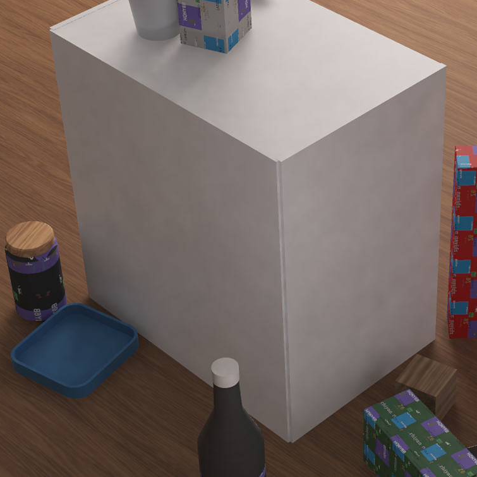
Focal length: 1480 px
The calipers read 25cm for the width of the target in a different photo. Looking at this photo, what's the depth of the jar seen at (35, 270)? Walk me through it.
Physical size ≈ 7.2 cm
Edges: (9, 275), (60, 267)
Apparent size = √((60 - 9)² + (275 - 267)²) = 52 px
Distance = focal length · physical size / apparent size = 1480 · 7.2 / 52 = 204.9 cm
